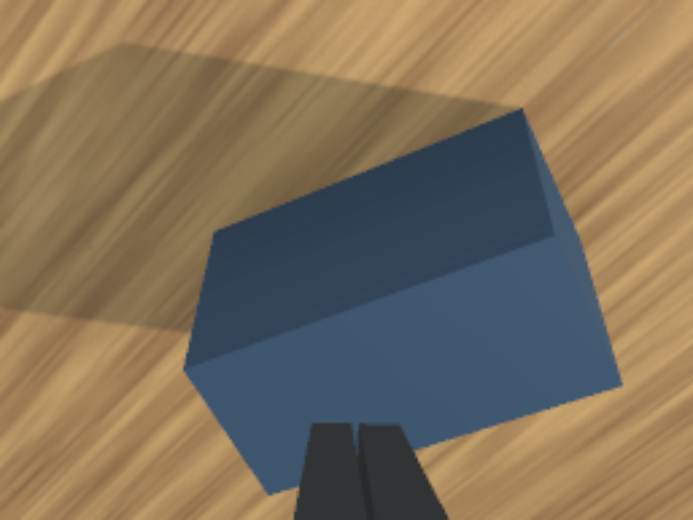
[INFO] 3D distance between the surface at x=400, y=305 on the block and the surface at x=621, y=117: 0.057 metres
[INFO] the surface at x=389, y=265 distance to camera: 0.174 metres
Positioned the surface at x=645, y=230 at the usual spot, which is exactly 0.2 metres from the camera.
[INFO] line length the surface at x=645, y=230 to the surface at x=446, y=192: 0.043 metres
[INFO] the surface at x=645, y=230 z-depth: 0.2 metres
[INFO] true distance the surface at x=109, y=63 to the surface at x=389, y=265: 0.059 metres
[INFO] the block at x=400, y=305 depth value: 0.162 metres
